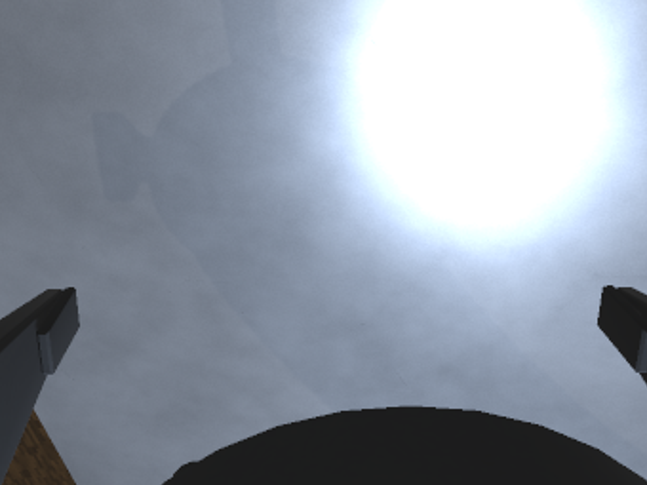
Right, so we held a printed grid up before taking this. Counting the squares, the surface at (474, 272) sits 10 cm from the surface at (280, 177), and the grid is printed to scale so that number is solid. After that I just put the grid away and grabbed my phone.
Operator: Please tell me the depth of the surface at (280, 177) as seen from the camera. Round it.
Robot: around 32 cm
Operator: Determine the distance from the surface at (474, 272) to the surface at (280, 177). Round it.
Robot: 10 cm
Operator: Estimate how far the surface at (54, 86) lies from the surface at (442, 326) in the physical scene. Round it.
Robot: around 21 cm
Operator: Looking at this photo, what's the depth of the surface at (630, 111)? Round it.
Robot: around 28 cm
